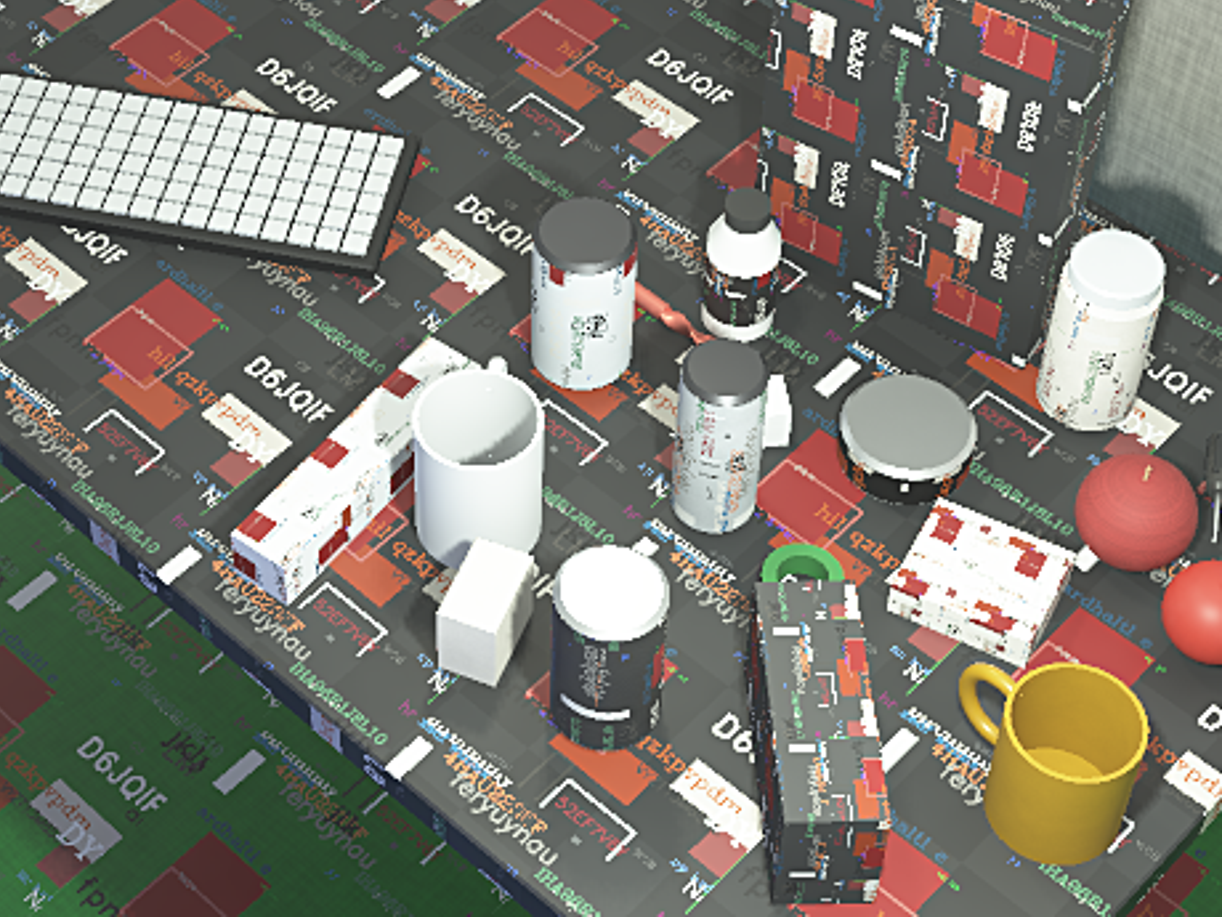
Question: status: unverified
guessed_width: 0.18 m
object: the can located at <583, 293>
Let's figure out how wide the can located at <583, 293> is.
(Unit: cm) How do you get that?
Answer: Distance from the camera: about 175.1 cm
Opposite edges: (532, 293), (633, 293)
Span in the image = 633 - 532 = 101 px
Focal length: about 2760 px
True span = distance from the camera * span in the image / focal length = 175.1 * 101 / 2760 = 6.4 cm
